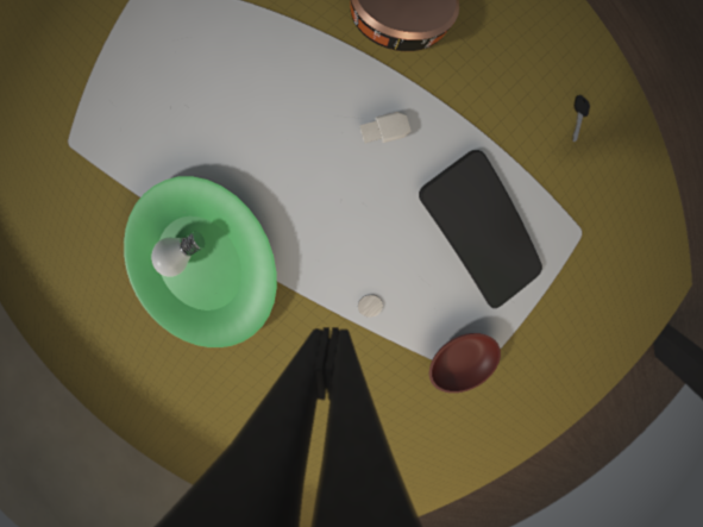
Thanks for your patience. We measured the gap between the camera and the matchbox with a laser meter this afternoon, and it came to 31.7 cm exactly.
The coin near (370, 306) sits 26.6 cm from the camera.
